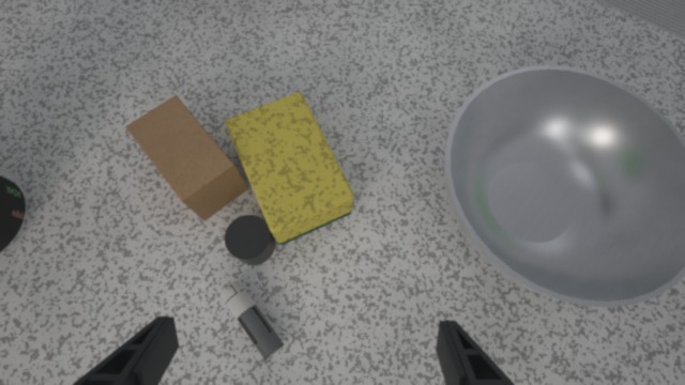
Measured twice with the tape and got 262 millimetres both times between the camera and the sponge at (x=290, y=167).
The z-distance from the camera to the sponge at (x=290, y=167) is 262 millimetres.
